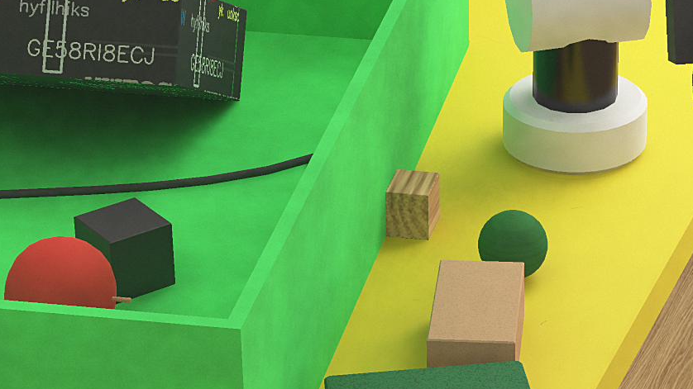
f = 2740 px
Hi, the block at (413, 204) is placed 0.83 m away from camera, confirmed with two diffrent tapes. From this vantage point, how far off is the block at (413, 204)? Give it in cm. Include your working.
Distance = 83.0 cm (as stated)
There's nothing to calculate: the depth is 83.0 cm.
